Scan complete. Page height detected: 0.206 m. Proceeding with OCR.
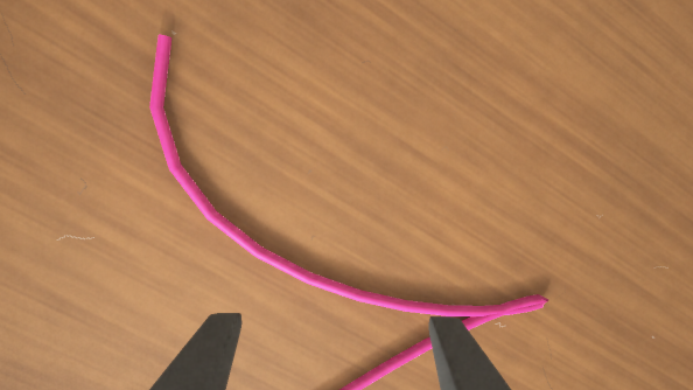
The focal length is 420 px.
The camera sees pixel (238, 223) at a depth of 0.198 m.
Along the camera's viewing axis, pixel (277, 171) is 0.198 m out.
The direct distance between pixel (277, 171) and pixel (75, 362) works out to 0.128 m.
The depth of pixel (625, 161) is 0.226 m.
